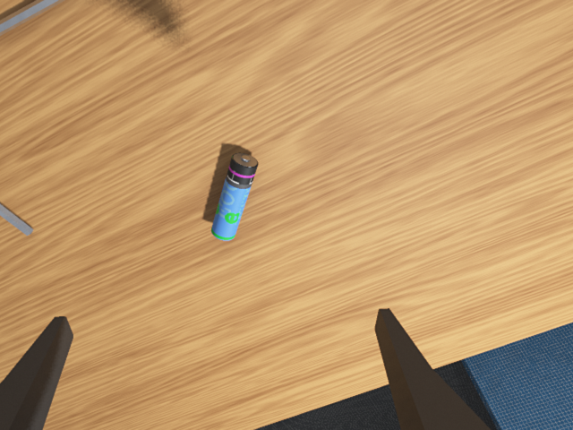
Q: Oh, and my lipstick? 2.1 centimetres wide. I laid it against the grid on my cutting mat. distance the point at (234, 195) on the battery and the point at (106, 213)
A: Around 7.5 centimetres
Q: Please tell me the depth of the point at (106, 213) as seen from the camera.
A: Around 24.3 centimetres
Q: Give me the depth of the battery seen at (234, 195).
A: Around 23.2 centimetres
